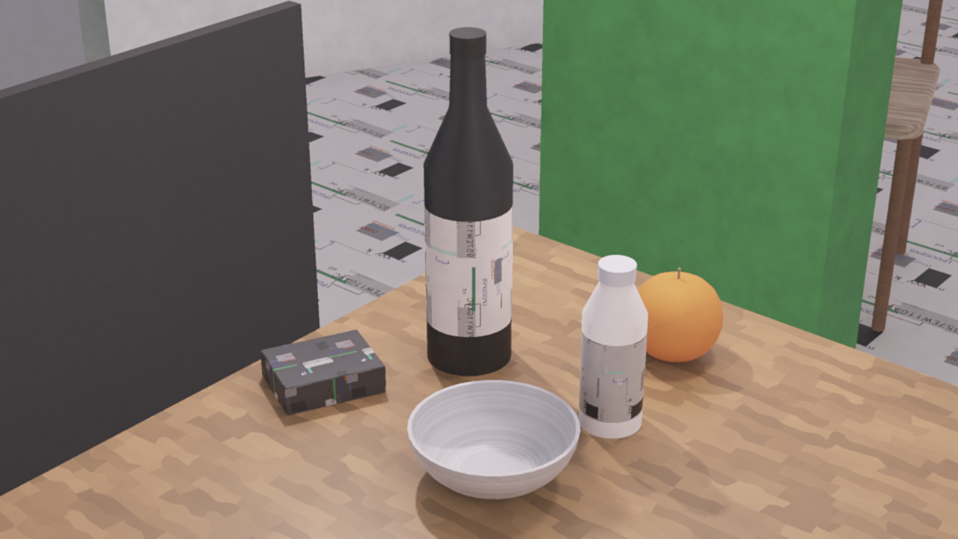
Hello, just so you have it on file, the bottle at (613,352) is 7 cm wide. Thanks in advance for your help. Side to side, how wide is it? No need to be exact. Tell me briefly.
Using the given value, 7 cm.
